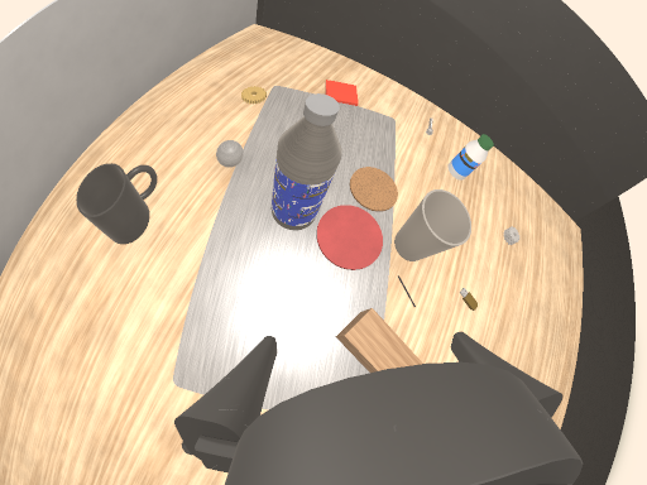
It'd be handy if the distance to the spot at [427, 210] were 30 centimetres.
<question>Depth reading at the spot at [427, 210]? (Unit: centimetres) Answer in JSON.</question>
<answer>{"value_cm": 38}</answer>
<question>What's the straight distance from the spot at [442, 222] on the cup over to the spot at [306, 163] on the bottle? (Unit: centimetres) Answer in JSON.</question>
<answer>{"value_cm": 23.7}</answer>
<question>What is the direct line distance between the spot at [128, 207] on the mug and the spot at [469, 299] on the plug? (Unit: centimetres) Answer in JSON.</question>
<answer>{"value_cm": 52.1}</answer>
